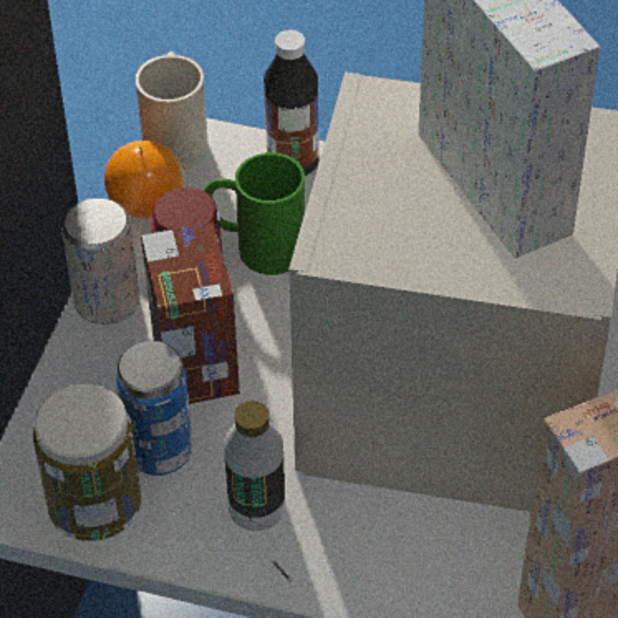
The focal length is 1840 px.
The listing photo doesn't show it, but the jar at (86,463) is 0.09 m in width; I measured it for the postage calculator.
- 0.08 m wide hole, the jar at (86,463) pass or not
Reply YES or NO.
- NO
